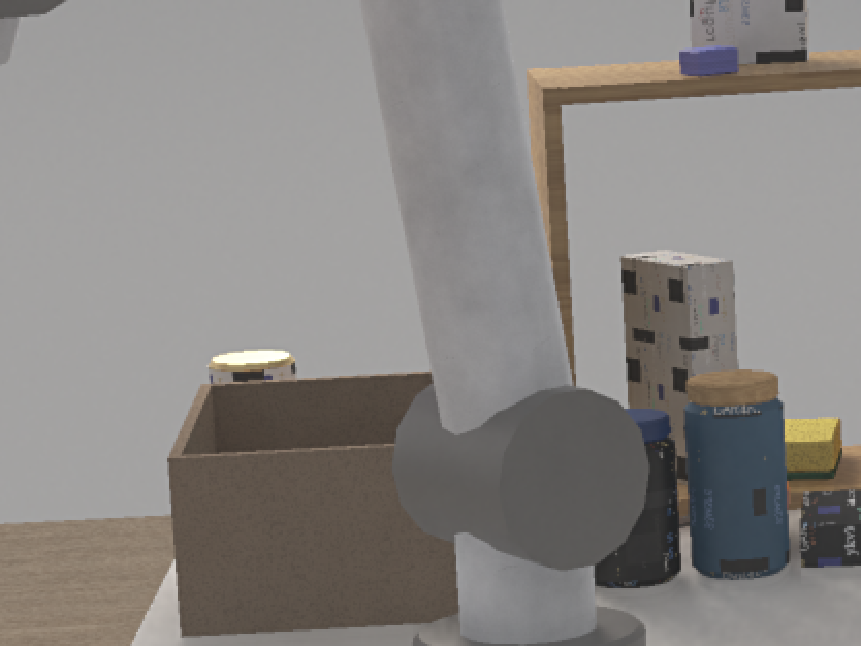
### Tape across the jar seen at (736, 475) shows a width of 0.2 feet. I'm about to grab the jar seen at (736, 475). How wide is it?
0.2 feet

